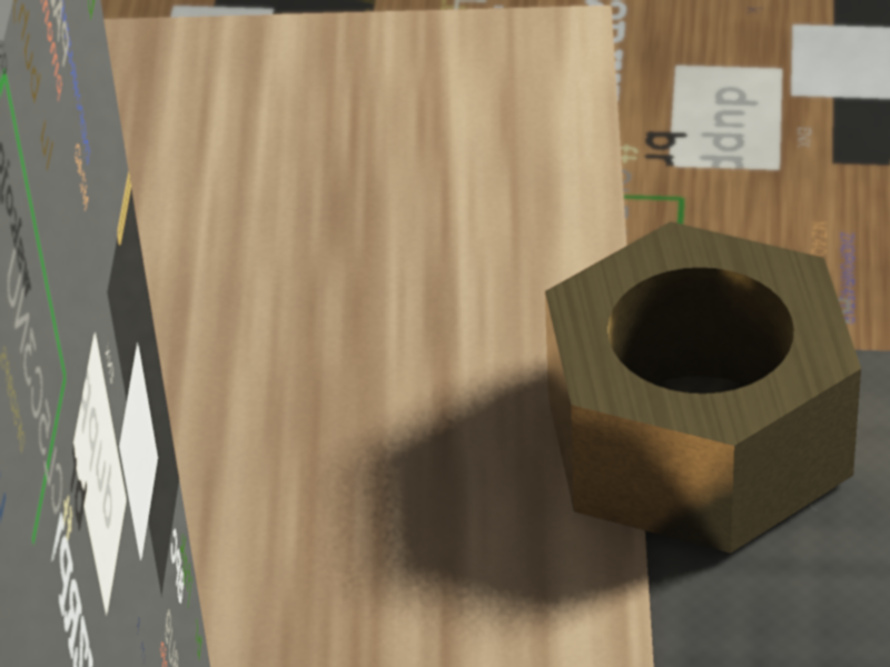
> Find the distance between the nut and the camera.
40.5 cm
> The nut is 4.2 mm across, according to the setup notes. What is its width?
That 4.2 mm doesn't fit this picture. I'd estimate 4.2 cm.
